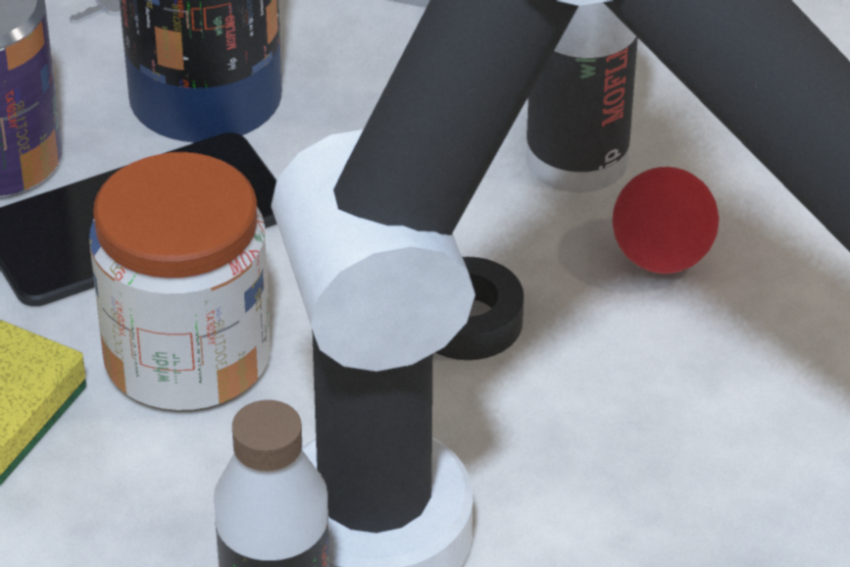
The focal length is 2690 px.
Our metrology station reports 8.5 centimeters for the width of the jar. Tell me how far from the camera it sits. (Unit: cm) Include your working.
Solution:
Actual size = 8.5 cm (as stated)
Edge pixels: (95, 290), (266, 271)
Apparent size = sqrt((266 - 95)**2 + (290 - 271)**2) = 172 px
Distance from the camera = focal length * actual size / apparent size = 2690 * 8.5 / 172 = 132.9 cm
